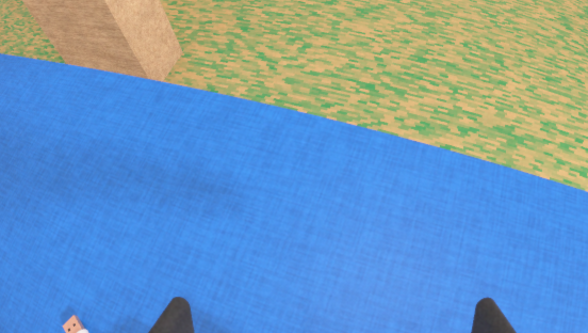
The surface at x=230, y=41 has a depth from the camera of 58.1 in.
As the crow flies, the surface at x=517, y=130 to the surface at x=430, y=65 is 14.4 in.
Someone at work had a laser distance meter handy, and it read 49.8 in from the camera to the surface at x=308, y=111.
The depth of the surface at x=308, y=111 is 49.8 in.
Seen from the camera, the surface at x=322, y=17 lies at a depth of 58.2 in.
